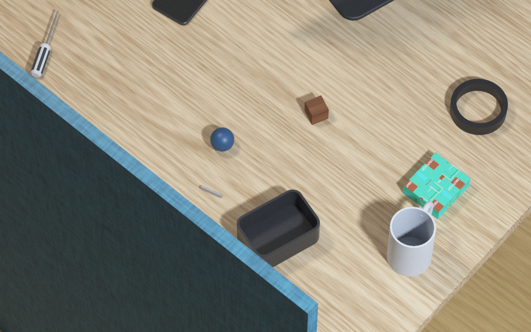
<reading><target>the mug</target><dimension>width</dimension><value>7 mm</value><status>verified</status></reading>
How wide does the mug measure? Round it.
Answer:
I think there's been a mix-up: it looks like 7 cm, not 7 mm.
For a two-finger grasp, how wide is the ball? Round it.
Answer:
4 cm
